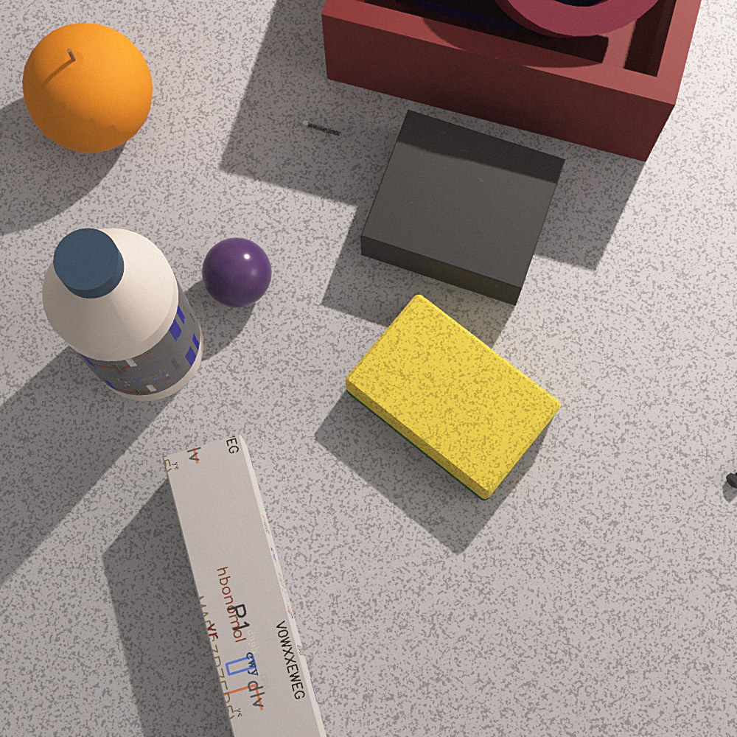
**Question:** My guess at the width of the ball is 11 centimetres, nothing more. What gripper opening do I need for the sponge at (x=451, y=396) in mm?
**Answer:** 69 millimeters.

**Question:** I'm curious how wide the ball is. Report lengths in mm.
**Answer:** 39 millimeters.

